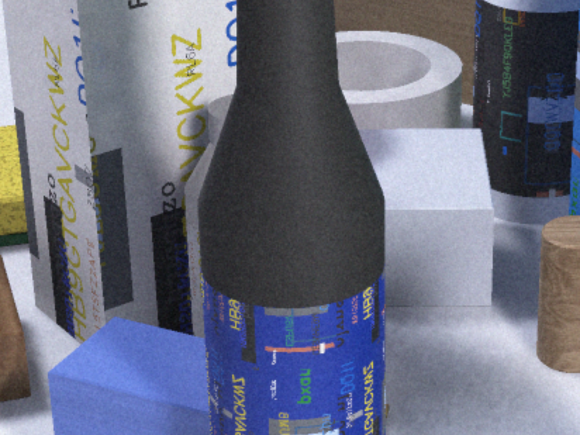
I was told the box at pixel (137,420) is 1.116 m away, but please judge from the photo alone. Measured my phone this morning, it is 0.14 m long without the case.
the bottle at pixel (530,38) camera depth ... 0.755 m.
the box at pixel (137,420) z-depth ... 0.579 m.
